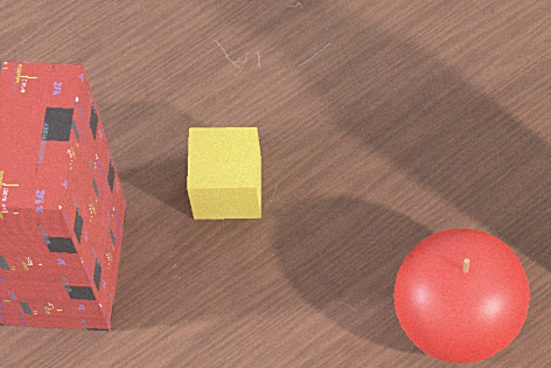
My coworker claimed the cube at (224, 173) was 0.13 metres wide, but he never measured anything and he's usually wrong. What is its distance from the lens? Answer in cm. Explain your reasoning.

Real span ≈ 3.6 cm
Edges: (188, 173), (260, 173)
Span in pixels = 260 − 188 = 72 px
Focal length ≈ 1510 px
Depth = focal length × real span ÷ span in pixels = 1510 × 3.6 ÷ 72 = 75.5 cm
